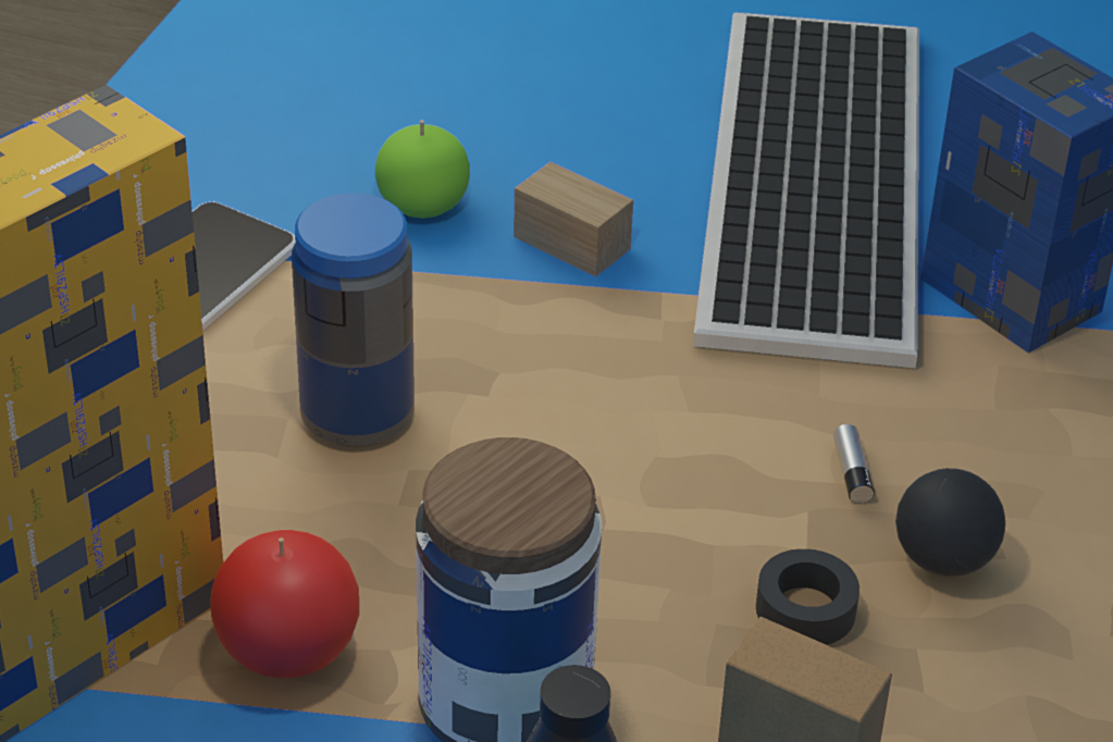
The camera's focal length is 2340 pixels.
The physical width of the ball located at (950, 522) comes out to 0.06 meters.
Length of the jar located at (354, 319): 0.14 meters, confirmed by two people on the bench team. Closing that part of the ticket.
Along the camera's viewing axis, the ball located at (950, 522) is 1.17 meters out.
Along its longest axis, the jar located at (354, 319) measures 0.14 meters.
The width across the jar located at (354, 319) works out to 0.06 meters.
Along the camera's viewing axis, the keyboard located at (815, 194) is 1.44 meters out.
